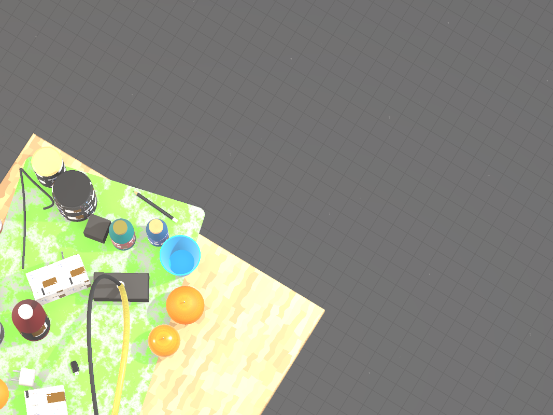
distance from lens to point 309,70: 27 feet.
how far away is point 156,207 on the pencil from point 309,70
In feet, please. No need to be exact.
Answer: 5
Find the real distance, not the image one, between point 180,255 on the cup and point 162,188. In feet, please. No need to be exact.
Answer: 4
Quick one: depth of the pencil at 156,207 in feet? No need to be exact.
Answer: 22
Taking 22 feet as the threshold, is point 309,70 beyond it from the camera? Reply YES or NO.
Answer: YES.
